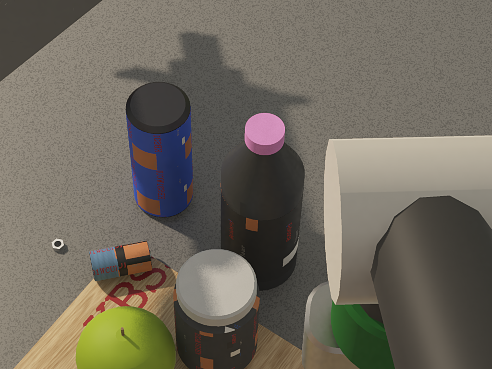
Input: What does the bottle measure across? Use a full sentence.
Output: For the bottle, the width is 65 mm.
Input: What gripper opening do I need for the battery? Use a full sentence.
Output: The width of the battery is 25 mm.
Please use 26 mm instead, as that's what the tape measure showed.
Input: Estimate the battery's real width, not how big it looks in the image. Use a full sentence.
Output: The width across the battery works out to 26 mm.
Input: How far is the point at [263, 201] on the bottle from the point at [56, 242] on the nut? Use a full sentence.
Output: Measured point to point, the point at [263, 201] on the bottle and the point at [56, 242] on the nut are 231 mm apart.
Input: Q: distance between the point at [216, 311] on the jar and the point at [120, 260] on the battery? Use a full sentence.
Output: As the crow flies, the point at [216, 311] on the jar to the point at [120, 260] on the battery is 150 mm.
